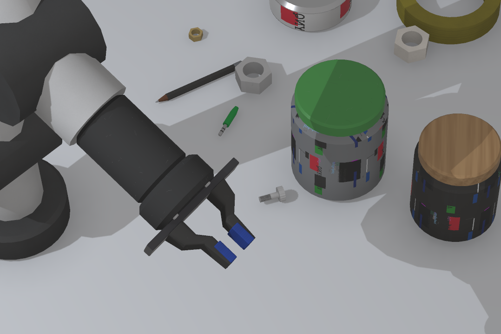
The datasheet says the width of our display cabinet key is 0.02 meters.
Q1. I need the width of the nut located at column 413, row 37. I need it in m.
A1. The span of the nut located at column 413, row 37 from edge to edge is 0.03 meters.

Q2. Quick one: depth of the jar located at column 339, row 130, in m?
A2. The range from the camera to the jar located at column 339, row 130 is 1.44 meters.

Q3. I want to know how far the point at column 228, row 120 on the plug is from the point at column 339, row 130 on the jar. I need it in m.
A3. A string stretched from the point at column 228, row 120 on the plug to the point at column 339, row 130 on the jar would measure 0.17 meters.

